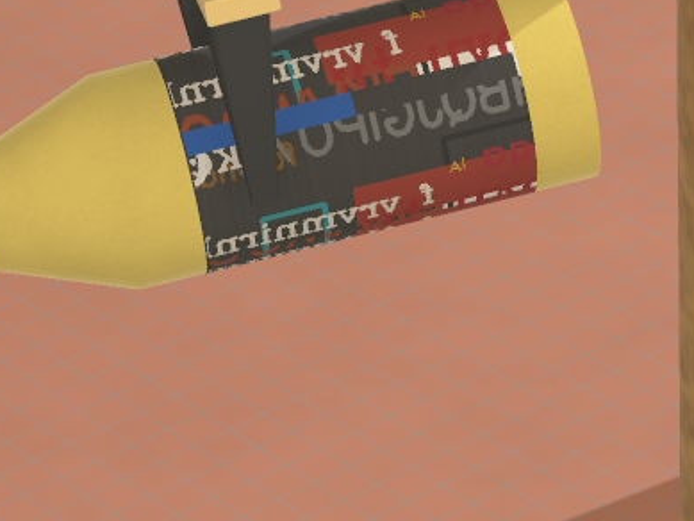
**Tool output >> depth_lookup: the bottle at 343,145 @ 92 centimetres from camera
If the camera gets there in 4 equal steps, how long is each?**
23 centimetres.

